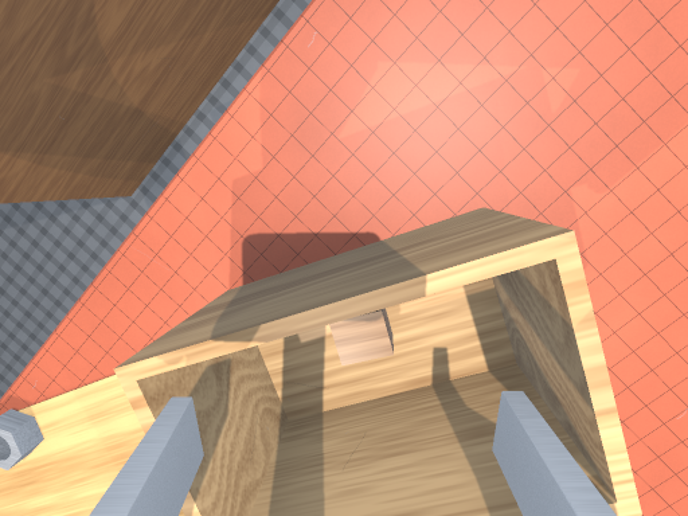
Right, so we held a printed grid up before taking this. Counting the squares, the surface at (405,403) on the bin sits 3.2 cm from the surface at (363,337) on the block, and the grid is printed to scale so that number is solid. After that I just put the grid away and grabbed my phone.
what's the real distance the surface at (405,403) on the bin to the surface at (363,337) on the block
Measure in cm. I'll go with the given 3.2 centimetres.
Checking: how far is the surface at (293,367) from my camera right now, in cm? 13.5 centimetres.
